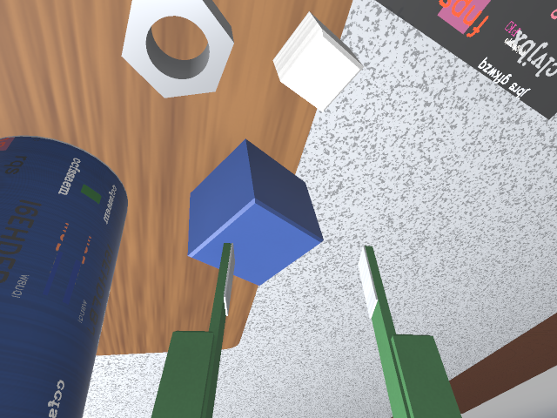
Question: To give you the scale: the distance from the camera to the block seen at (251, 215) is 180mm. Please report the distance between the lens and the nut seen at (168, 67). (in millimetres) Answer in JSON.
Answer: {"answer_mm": 163}

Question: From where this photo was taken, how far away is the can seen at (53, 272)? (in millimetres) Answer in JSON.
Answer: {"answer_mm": 143}

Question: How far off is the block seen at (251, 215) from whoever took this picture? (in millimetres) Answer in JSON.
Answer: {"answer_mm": 180}

